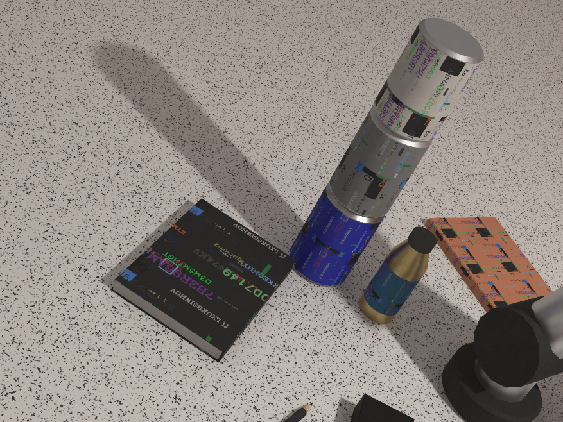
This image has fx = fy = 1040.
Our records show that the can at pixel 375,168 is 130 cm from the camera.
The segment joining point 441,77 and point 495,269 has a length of 48.6 cm.
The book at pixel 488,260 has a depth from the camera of 161.5 cm.
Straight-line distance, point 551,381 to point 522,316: 26.3 cm.
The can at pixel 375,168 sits 130 cm from the camera.
